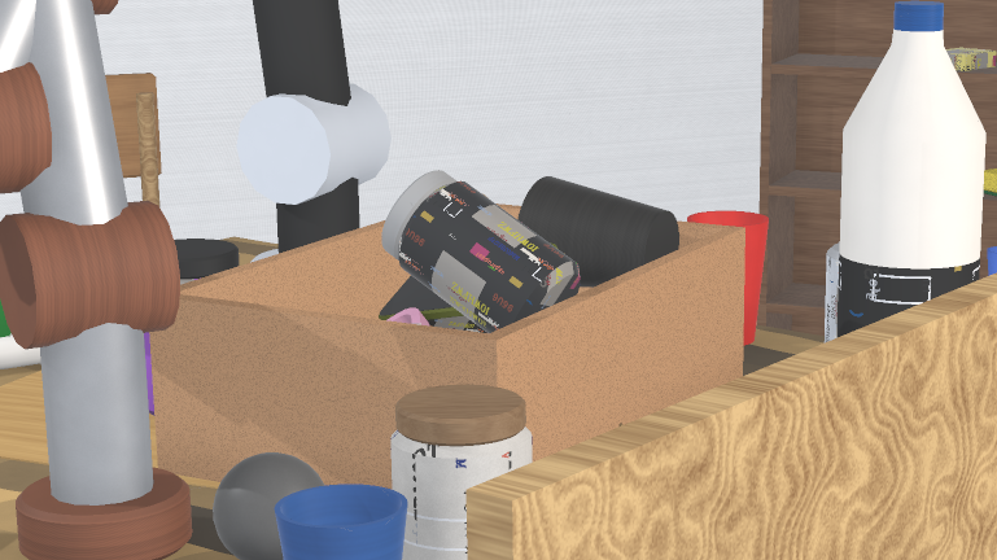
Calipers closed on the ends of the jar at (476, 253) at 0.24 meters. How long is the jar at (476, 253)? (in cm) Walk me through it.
Actual size = 24.0 cm (given)
No estimate is needed, so the answer is 24.0 cm.
